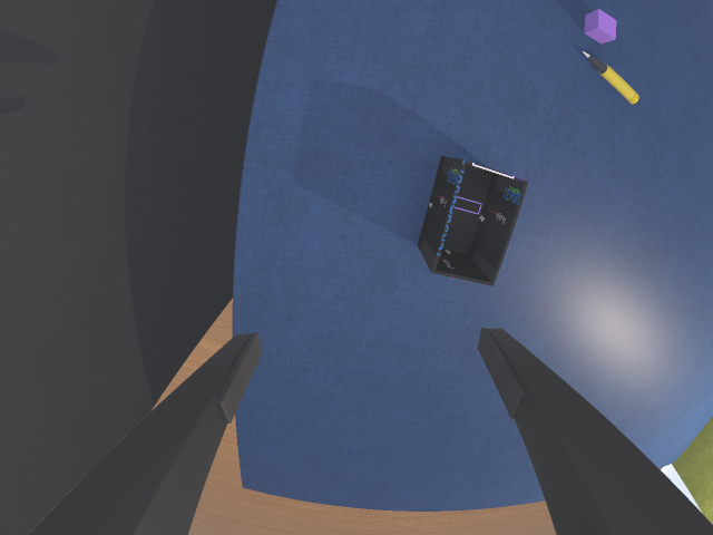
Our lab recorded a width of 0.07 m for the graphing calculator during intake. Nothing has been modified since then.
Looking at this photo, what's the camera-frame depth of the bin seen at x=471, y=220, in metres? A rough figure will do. around 0.31 m
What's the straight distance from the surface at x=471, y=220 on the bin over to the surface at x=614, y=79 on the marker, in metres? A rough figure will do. around 0.25 m
